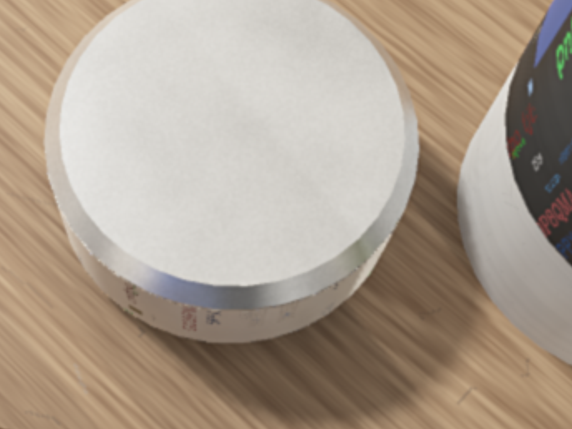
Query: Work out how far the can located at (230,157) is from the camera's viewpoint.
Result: That's 21.1cm.
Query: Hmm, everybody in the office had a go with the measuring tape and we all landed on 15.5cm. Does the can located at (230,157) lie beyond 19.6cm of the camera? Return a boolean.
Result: False
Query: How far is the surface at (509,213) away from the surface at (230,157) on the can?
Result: I get 4.6cm.
